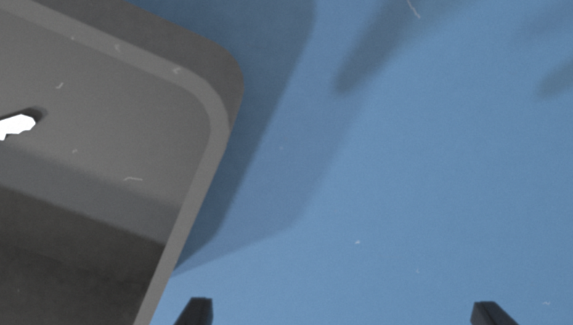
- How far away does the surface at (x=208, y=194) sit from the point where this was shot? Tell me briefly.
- Depth: 16.7 centimetres.
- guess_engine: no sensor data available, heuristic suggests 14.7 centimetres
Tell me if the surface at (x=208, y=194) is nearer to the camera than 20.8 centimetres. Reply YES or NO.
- YES
